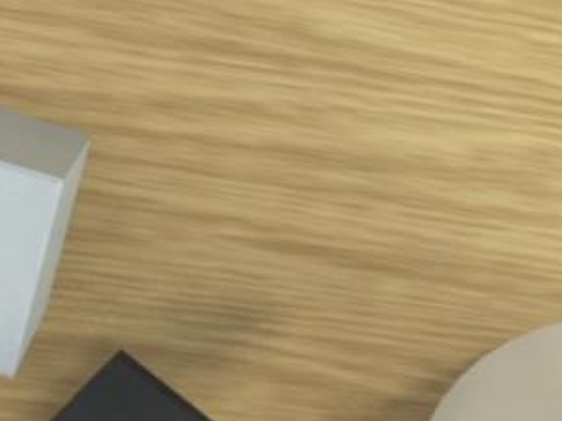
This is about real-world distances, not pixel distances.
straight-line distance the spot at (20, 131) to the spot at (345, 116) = 6 cm
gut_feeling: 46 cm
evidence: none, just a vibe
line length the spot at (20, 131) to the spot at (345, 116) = 6 cm
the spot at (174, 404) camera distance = 21 cm
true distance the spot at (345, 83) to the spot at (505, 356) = 6 cm
